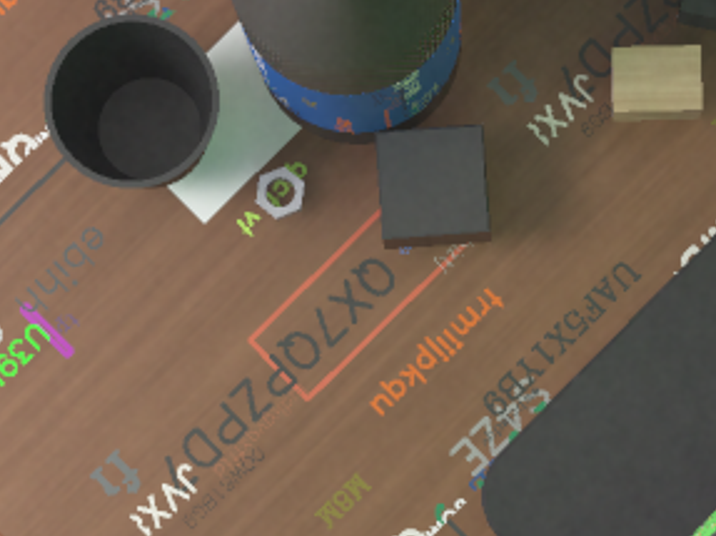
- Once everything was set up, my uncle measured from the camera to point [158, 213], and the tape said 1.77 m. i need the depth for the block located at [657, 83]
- Roughly 1.74 m
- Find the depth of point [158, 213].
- 1.77 m
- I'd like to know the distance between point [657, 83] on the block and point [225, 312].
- Roughly 0.21 m
